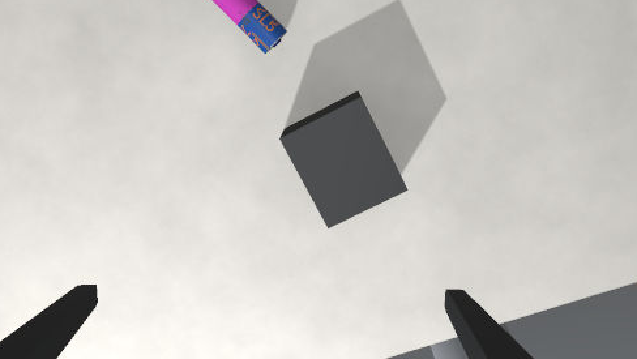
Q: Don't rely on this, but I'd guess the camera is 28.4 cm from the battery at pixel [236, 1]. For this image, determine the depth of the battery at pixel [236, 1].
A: 36.4 cm
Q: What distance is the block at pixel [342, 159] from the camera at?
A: 37 cm
